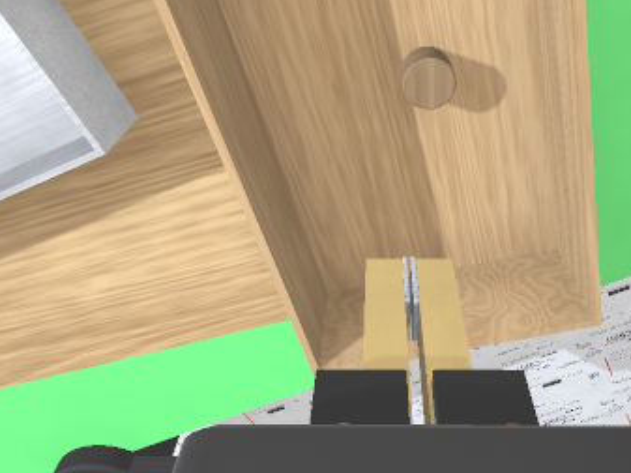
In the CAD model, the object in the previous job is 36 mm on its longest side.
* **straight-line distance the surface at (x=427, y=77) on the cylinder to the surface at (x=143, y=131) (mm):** 169
